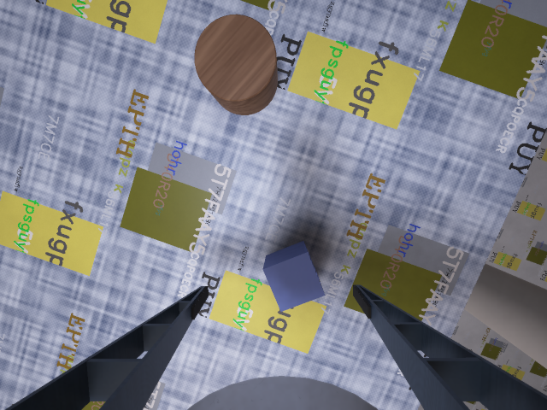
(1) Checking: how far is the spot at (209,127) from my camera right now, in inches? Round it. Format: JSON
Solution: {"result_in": 9}
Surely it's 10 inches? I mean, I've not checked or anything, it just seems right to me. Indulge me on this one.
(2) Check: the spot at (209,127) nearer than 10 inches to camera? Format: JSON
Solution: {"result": true}
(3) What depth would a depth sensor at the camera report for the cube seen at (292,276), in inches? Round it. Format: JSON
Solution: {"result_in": 8}
